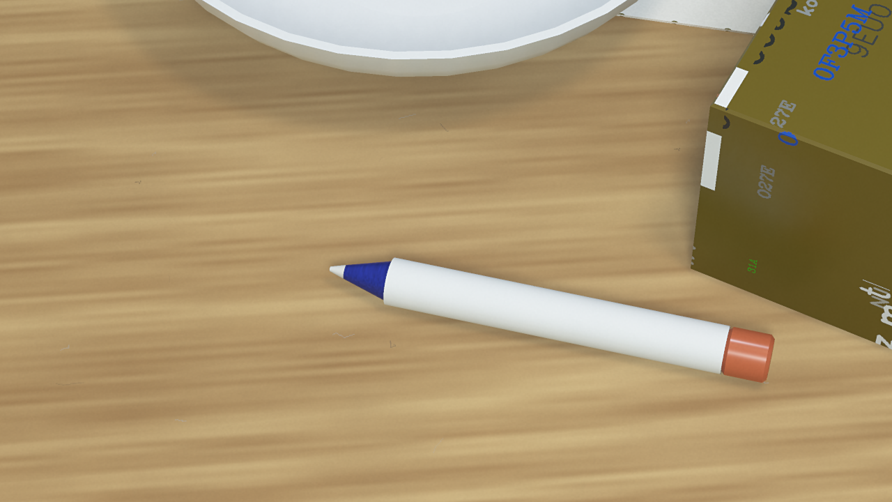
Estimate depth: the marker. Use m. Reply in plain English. About 0.651 m from the camera.
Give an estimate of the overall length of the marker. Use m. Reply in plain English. About 0.126 m.
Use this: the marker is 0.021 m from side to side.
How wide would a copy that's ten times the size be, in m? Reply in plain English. It works out to 0.21 m.
